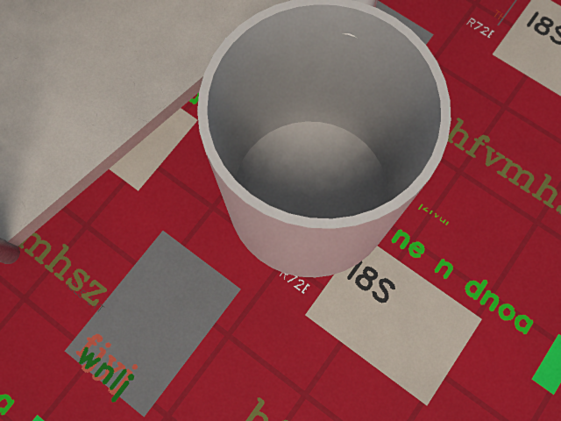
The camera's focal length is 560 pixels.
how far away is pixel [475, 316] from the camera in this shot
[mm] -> Roughly 249mm.
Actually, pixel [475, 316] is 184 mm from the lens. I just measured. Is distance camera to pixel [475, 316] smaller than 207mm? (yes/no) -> yes
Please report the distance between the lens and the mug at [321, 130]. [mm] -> Depth: 199mm.
